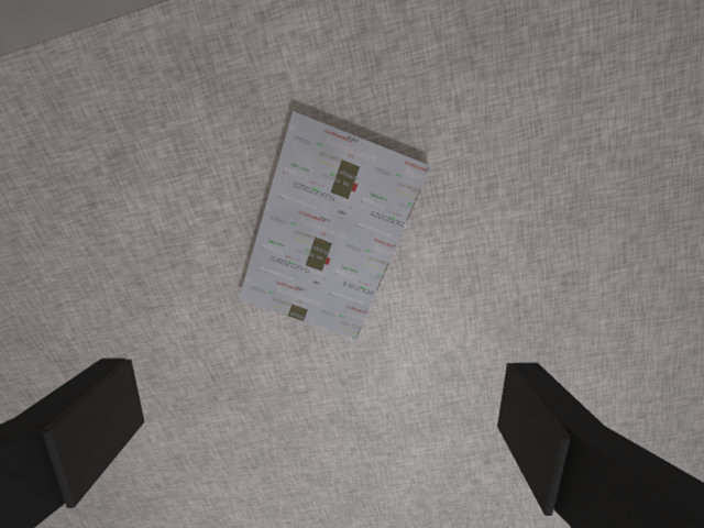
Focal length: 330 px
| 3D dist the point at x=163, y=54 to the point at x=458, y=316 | 34.5 centimeters |
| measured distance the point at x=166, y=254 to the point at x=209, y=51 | 18.1 centimeters |
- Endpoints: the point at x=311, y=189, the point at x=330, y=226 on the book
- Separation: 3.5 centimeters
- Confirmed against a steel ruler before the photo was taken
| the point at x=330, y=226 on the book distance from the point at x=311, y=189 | 3.5 centimeters |
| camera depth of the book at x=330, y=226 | 29.5 centimeters |
